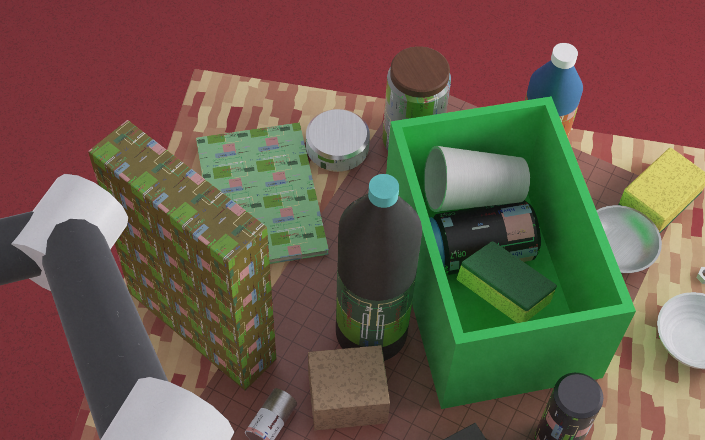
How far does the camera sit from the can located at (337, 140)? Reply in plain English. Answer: Looks like 1.5 metres.
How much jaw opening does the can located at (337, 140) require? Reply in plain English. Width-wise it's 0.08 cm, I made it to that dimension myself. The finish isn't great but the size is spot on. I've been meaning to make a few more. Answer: Roughly 0.08 metres. The 0.08 cm figure must have the wrong number or unit.
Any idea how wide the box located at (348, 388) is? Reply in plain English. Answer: The box located at (348, 388): about 0.09 metres.
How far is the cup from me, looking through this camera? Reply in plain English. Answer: 1.34 metres, roughly.
